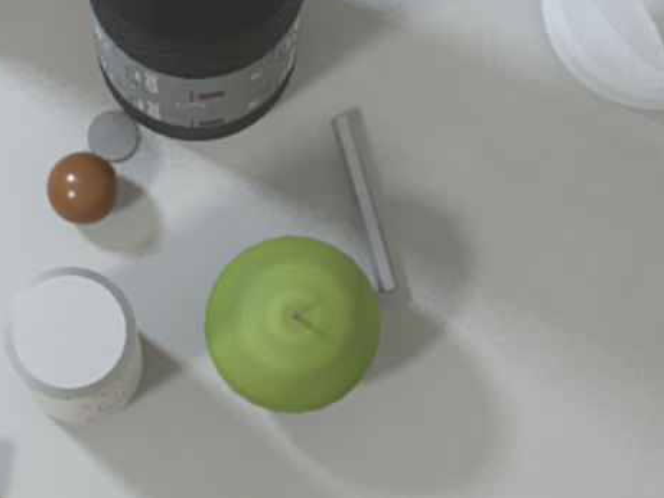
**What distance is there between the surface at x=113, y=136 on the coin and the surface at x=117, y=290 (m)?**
Somewhere around 0.15m.

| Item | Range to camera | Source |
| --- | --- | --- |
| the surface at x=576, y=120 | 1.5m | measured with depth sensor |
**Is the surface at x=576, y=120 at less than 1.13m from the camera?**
no

